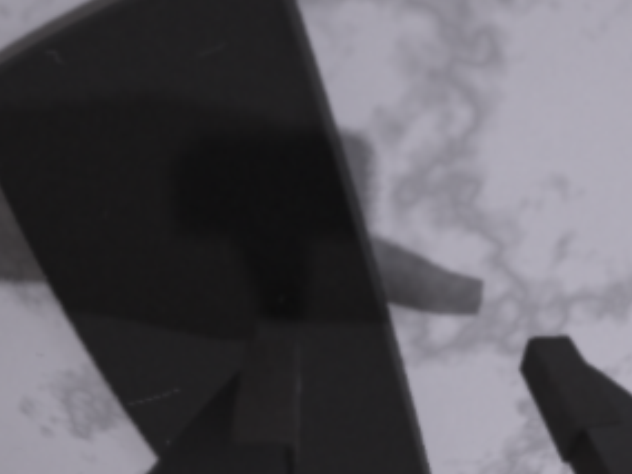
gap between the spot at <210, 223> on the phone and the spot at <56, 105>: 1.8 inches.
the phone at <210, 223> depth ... 4.5 inches
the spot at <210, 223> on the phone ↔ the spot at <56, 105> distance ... 1.8 inches
